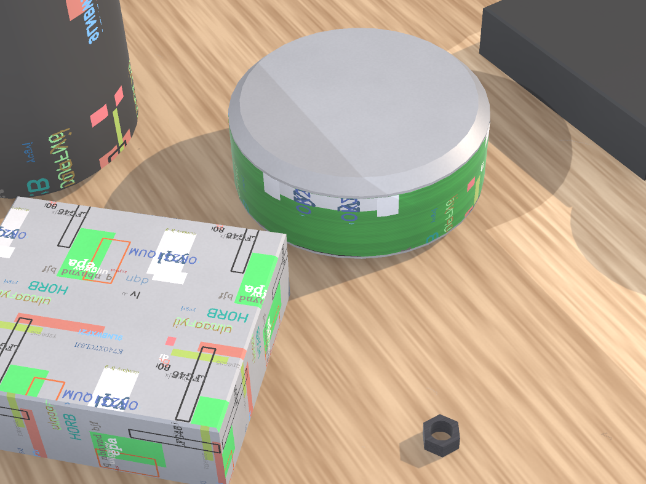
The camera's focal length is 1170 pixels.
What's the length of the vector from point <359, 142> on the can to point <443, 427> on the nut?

93mm

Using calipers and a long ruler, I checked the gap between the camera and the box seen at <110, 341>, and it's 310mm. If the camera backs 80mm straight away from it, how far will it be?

390mm

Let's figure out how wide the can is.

80mm

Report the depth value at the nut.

319mm

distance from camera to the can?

354mm

